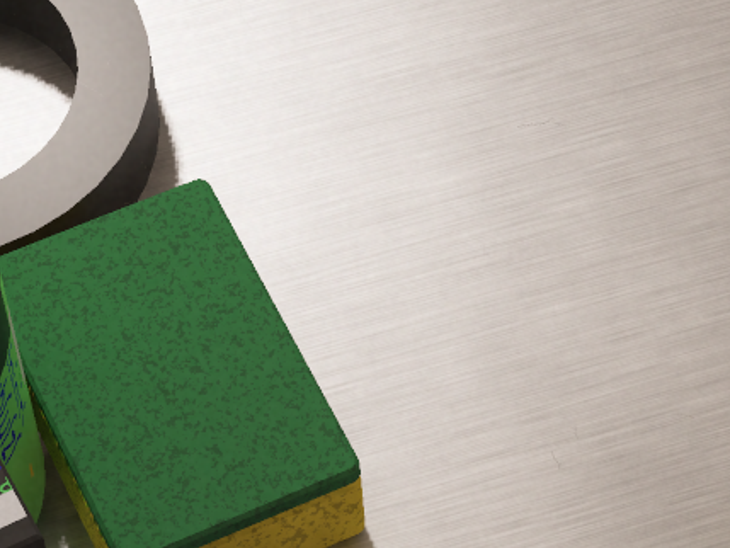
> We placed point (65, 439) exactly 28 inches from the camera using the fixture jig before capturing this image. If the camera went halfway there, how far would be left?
14 inches
